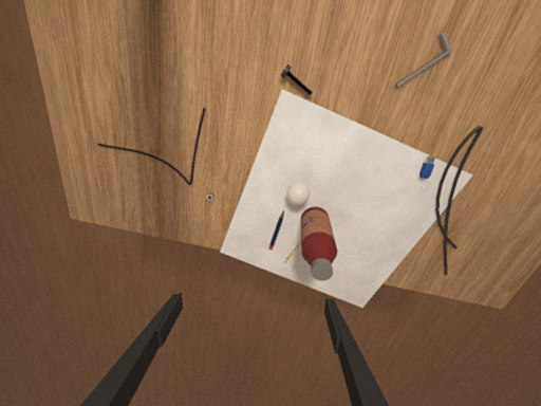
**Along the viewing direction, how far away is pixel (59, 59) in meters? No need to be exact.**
0.4 m

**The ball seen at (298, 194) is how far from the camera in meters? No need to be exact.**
0.41 m

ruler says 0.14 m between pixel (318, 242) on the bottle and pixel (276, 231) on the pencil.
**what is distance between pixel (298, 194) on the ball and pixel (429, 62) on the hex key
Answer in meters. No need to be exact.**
0.27 m

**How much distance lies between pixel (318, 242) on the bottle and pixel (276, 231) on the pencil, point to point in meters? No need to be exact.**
0.14 m

